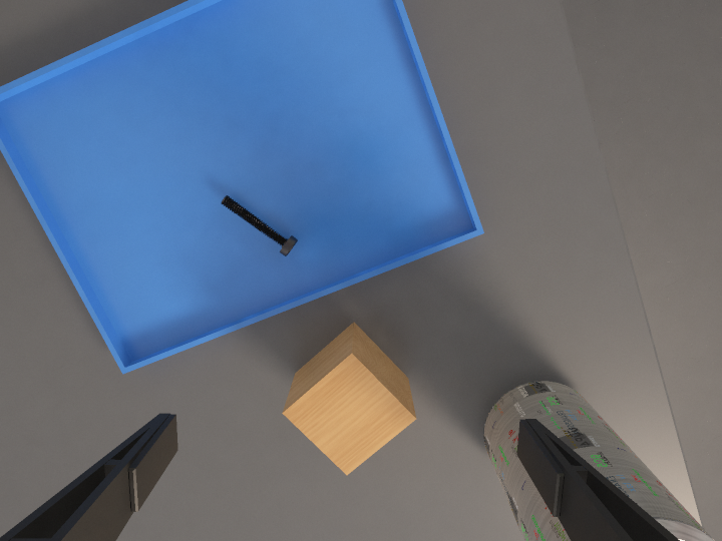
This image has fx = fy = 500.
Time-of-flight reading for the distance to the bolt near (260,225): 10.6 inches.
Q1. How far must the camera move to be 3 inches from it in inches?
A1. 7.6 inches

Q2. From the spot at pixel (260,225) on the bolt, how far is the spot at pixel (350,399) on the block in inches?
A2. 4.1 inches

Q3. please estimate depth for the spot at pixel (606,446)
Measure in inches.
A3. 9 inches

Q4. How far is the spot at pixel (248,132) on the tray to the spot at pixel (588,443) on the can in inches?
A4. 9 inches

